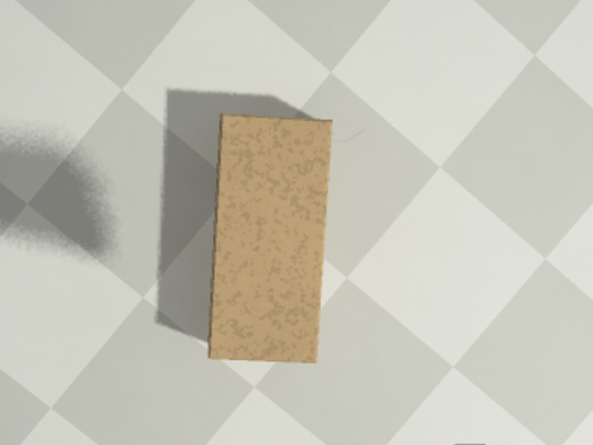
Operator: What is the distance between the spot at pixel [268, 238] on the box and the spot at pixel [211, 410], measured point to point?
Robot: around 68 mm
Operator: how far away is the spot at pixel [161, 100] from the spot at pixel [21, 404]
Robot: around 113 mm
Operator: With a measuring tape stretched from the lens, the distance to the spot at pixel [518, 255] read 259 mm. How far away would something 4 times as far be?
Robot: 1036 mm
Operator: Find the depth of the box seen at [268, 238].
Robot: around 229 mm
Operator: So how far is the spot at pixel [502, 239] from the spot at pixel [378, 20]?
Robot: around 80 mm
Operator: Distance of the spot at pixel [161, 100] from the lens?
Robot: around 243 mm
